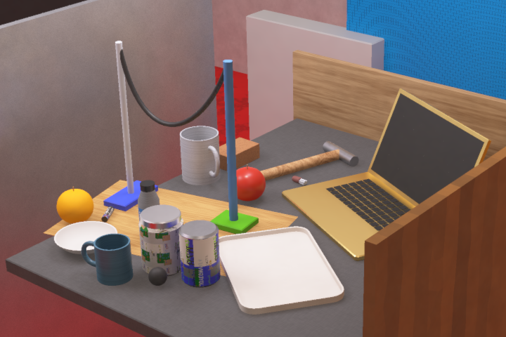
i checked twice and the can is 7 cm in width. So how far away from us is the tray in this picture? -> Approximately 206 cm.
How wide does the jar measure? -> Approximately 7 cm.
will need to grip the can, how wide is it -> 7 cm.
